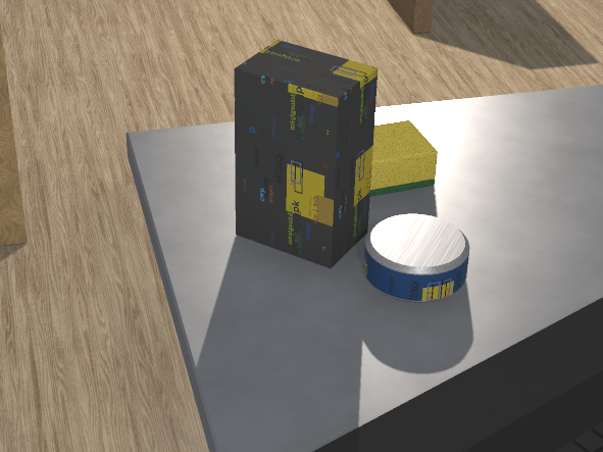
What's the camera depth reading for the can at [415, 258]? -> Close to 97.5 cm.
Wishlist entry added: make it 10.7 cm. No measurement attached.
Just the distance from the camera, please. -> About 97.5 cm from the camera.
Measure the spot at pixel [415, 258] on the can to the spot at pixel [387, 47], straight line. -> 232.1 cm
